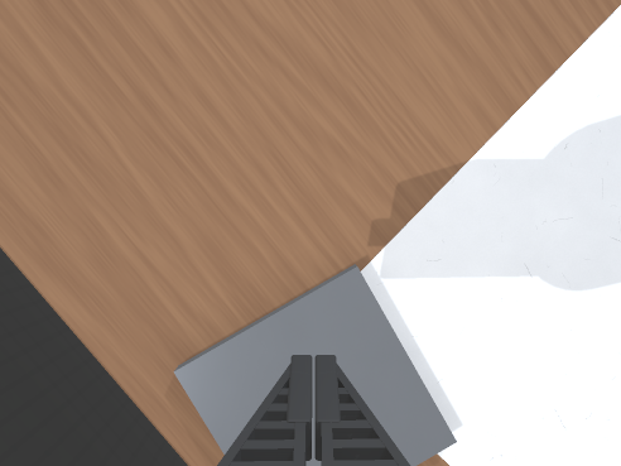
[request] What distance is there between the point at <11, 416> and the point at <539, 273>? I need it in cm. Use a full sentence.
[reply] The direct distance between the point at <11, 416> and the point at <539, 273> works out to 45.7 centimeters.
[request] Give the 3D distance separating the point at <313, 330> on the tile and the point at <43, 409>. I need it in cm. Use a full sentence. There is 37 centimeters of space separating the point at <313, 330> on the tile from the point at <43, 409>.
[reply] Measured in 3D, the distance from the point at <313, 330> on the tile to the point at <43, 409> is 37 centimeters.
